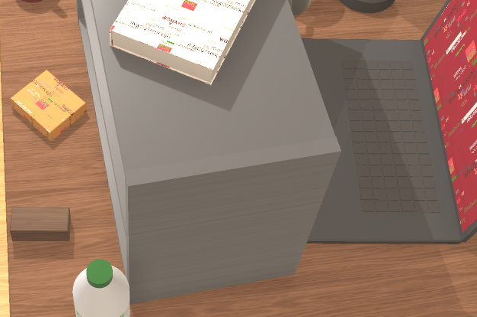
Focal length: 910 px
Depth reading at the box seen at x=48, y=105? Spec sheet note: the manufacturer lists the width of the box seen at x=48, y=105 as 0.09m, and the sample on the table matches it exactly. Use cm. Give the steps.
Real size ≈ 9.0 cm (from the question)
Edges: (26, 85), (71, 124)
Apparent size = √((71 − 26)² + (124 − 85)²) = 60 px
Depth = focal length × real size ÷ apparent size = 910 × 9.0 ÷ 60 = 136.5 cm
